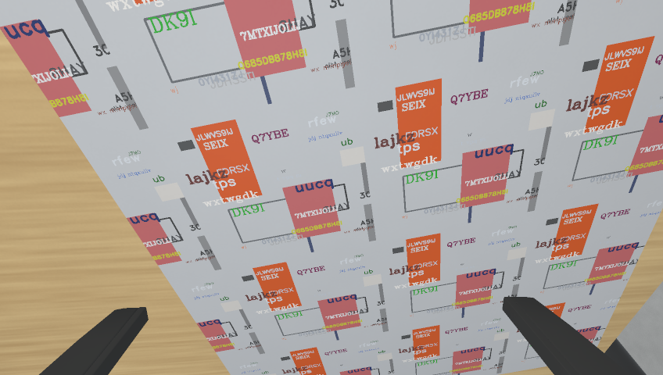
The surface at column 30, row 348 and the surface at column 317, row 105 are 179mm apart.
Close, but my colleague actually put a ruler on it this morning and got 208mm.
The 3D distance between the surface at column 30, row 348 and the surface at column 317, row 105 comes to 208mm.
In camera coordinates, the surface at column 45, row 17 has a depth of 105mm.
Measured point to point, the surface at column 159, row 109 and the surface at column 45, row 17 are 39mm apart.
